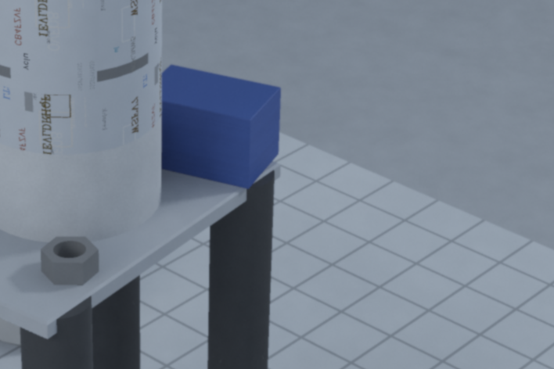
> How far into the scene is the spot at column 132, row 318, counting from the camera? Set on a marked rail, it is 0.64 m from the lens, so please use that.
0.64 m.
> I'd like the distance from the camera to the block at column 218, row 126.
Approx. 0.566 m.
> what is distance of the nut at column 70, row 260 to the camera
Approx. 0.518 m.
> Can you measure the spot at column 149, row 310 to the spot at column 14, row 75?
Approx. 0.254 m.
